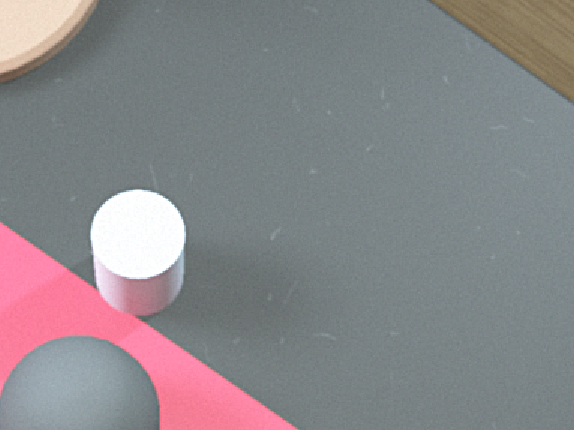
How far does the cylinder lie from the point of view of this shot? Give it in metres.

0.716

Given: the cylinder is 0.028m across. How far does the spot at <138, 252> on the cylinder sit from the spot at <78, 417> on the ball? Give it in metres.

0.061

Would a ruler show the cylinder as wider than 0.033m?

no

